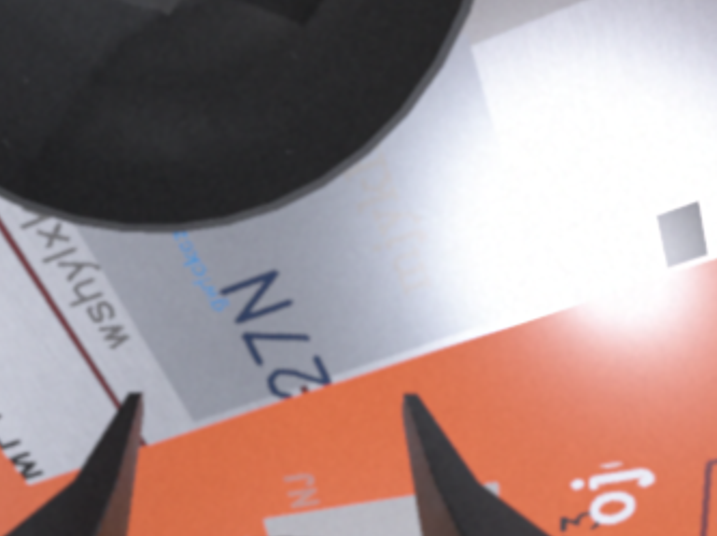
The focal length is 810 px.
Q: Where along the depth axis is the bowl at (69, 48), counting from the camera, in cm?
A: About 27.2 cm.
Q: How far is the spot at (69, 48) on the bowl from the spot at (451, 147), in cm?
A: About 14.8 cm.
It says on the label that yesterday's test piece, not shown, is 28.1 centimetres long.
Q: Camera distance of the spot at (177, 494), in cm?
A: About 40.3 cm.
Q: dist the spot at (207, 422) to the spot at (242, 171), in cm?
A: About 16 cm.
